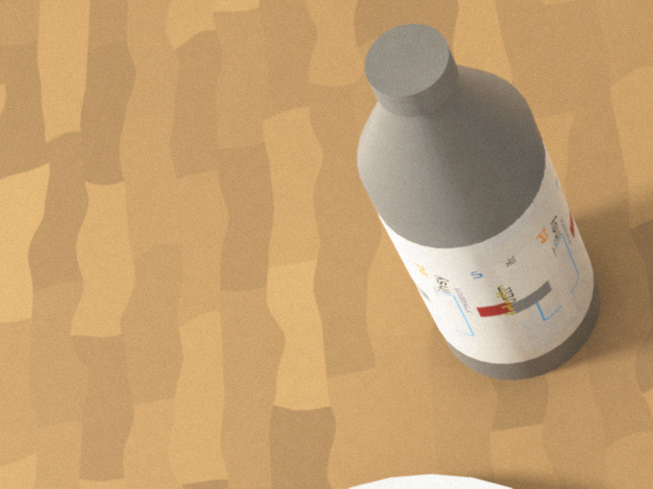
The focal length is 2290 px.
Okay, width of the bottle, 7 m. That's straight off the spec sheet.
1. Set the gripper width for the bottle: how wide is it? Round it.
It looks closer to 7 centimetres, so I'd double-check that 7 m.
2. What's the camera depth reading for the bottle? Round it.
Around 81 centimetres
